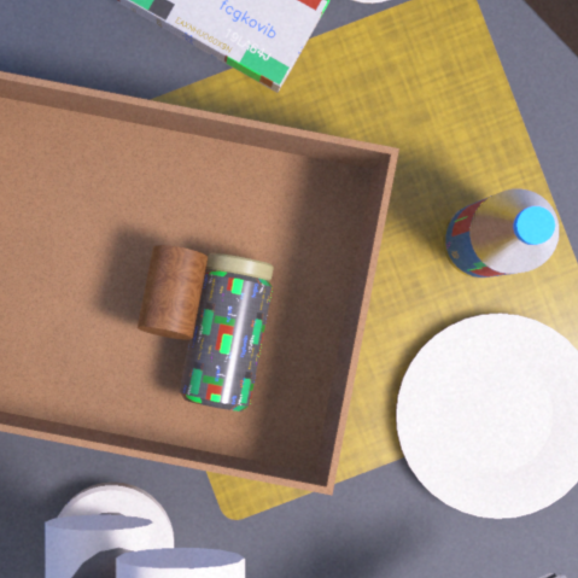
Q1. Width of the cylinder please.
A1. 49 mm

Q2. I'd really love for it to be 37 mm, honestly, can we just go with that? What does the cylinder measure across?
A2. 49 mm

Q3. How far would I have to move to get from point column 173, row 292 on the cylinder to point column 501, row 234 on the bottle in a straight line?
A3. 287 mm

